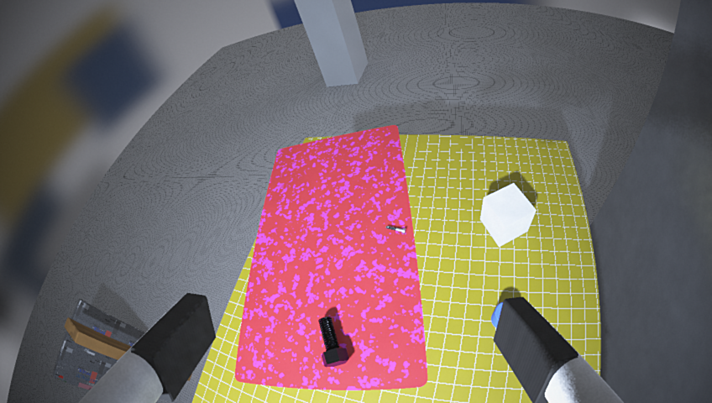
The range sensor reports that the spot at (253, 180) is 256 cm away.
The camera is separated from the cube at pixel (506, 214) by 45.6 cm.
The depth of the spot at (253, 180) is 256 cm.
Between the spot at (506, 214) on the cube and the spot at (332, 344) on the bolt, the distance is 36.1 cm.
